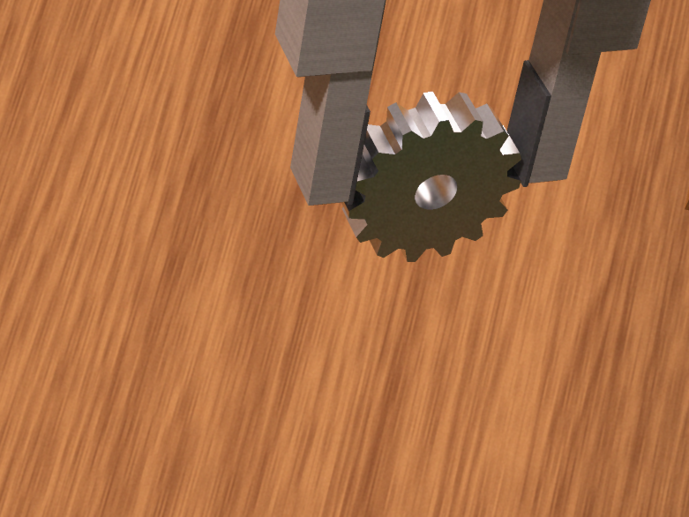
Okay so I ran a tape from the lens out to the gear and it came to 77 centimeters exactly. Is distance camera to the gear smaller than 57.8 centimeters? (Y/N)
N
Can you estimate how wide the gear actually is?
6.5 centimeters
